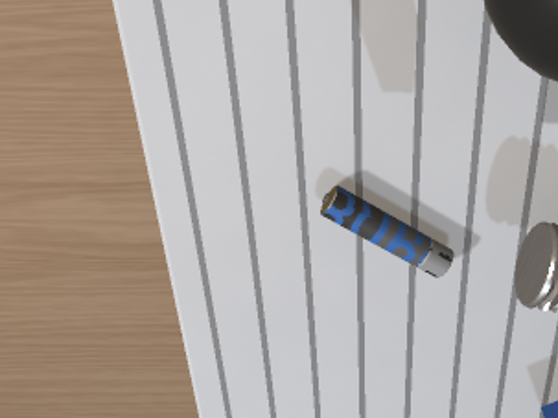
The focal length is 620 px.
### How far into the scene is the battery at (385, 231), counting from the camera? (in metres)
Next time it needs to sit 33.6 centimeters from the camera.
0.188 meters from the camera.

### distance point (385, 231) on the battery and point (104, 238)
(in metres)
About 1.041 meters.

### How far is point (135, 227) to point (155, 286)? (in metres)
About 0.13 meters, straight-line.

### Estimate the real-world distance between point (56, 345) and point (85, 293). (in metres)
Estimated: 0.157 meters.

